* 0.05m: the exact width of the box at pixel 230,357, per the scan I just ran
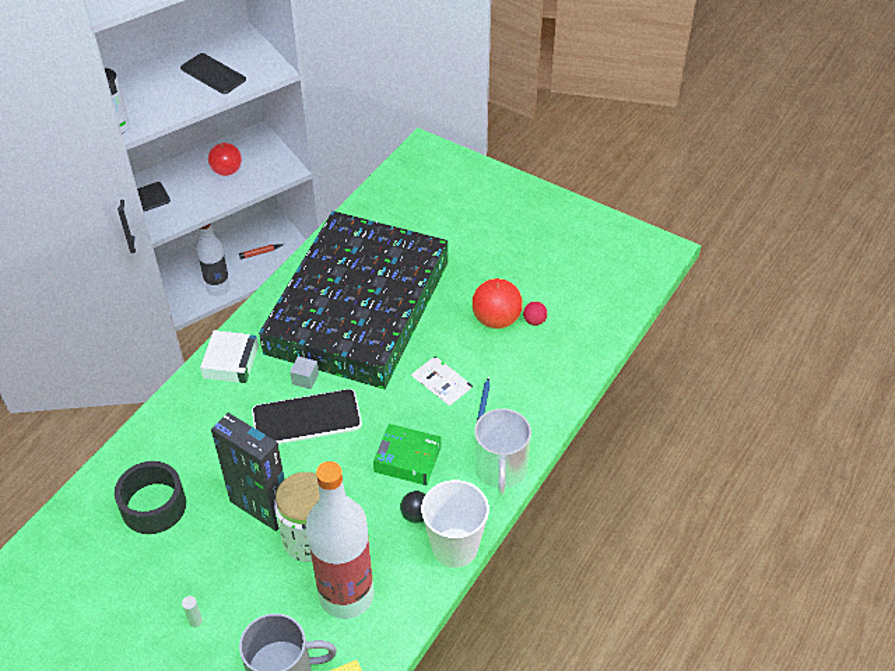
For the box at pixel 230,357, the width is 0.05m.
